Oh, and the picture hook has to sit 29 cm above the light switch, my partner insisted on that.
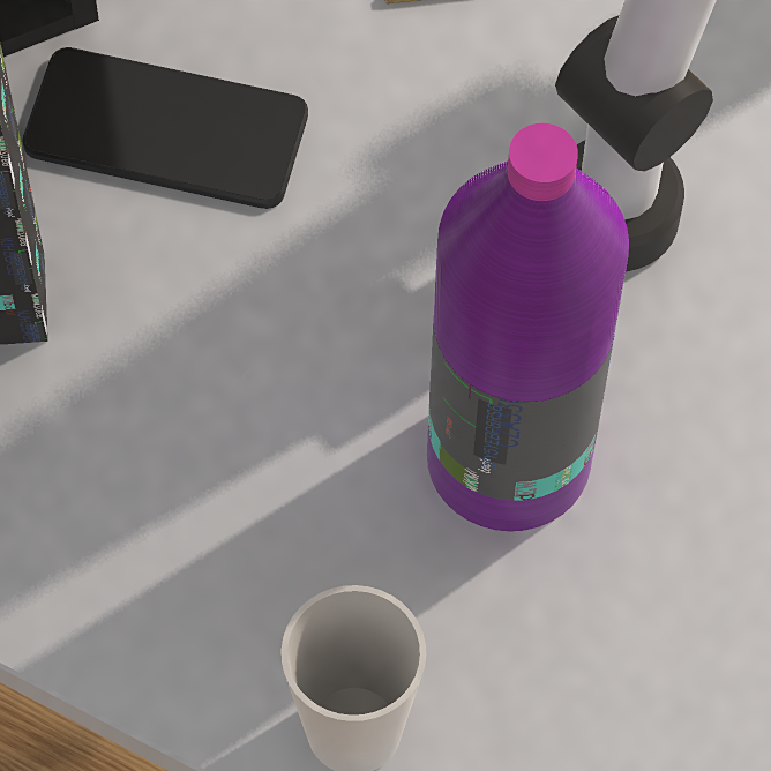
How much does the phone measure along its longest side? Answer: 15 cm
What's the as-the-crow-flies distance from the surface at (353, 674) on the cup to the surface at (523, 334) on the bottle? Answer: 24 cm
